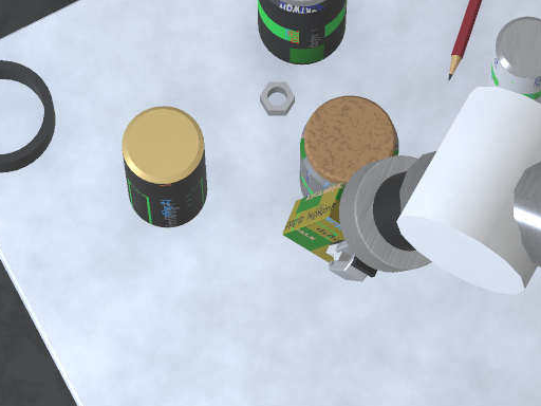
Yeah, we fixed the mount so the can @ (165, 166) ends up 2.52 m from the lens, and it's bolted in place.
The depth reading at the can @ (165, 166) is 2.52 m.
